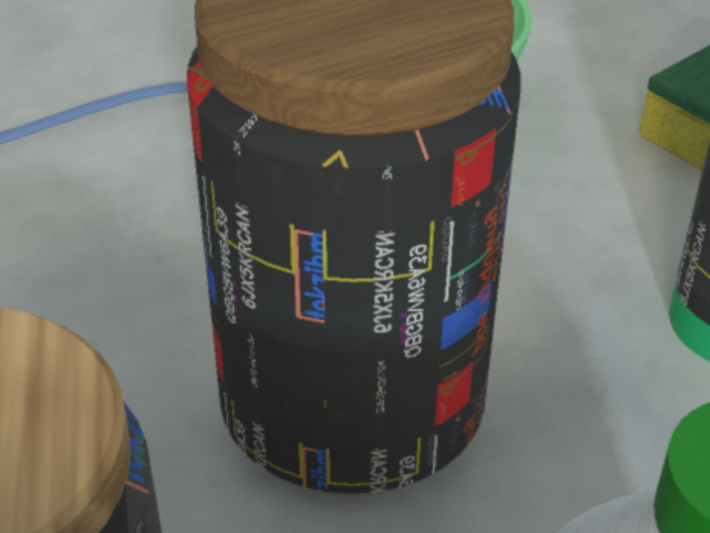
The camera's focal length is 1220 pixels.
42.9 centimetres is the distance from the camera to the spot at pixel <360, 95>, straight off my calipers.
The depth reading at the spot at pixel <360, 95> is 42.9 centimetres.
